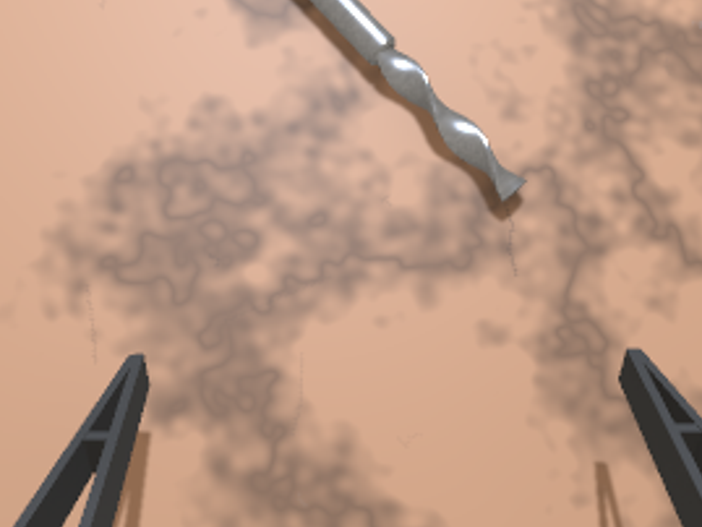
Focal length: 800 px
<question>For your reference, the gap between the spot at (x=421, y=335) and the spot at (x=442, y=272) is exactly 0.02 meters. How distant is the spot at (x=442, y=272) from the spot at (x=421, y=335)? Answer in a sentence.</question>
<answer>The segment joining the spot at (x=421, y=335) and the spot at (x=442, y=272) has a length of 0.02 meters.</answer>
